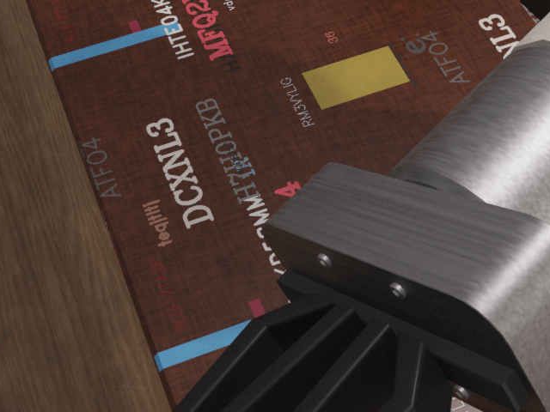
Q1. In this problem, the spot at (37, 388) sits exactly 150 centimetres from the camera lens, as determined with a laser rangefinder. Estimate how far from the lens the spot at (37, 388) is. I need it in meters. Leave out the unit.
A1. 1.5

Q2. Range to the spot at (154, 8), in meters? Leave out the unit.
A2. 0.676

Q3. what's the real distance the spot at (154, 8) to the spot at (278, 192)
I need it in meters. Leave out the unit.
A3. 0.17

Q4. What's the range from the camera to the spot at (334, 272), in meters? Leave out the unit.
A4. 0.359

